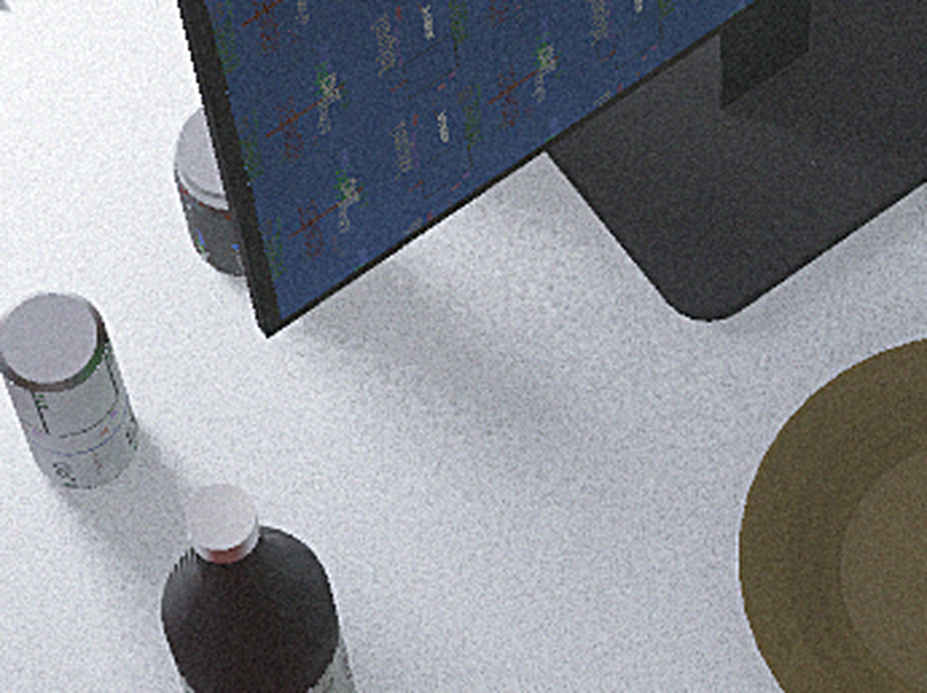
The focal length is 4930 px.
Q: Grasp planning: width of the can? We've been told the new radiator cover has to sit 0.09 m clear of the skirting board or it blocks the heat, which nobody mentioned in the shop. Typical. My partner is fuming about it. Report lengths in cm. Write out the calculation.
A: Depth ~ 230.2 cm
Opposite edges: (13, 406), (120, 370)
Size in pixels = sqrt((120 - 13)**2 + (406 - 370)**2) = 113 px
Real size = depth * size in pixels / focal length = 230.2 * 113 / 4930 = 5.3 cm
